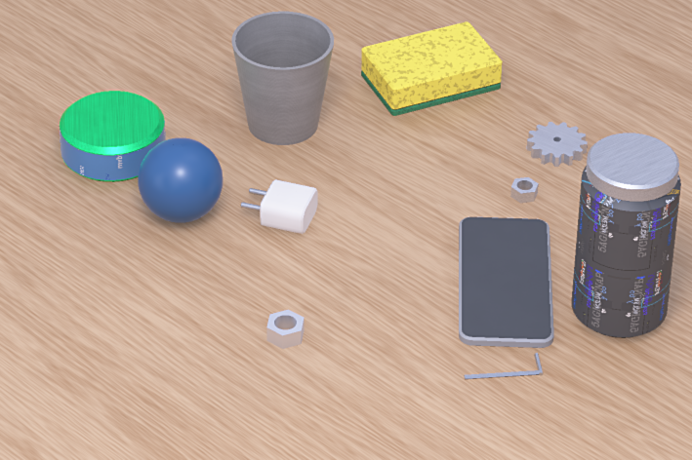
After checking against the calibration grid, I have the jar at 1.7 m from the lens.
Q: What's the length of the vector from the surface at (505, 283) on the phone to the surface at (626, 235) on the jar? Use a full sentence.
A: A string stretched from the surface at (505, 283) on the phone to the surface at (626, 235) on the jar would measure 0.12 m.
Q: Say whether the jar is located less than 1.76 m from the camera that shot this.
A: yep
